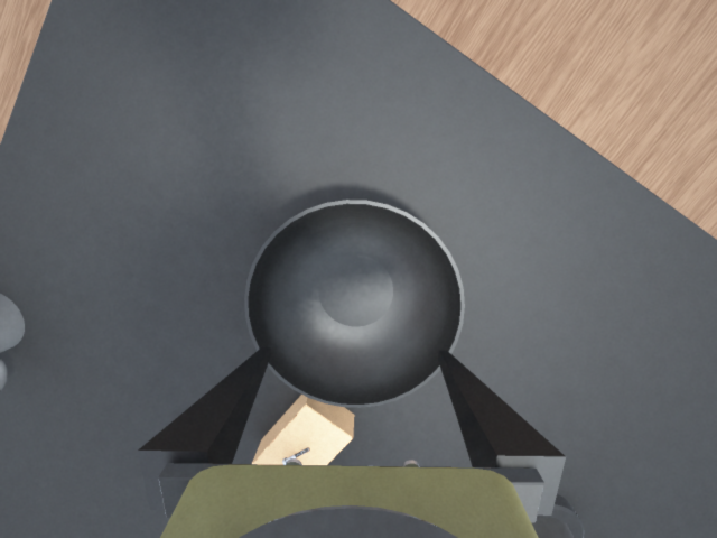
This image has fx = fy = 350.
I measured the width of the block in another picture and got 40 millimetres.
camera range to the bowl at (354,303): 348 millimetres.
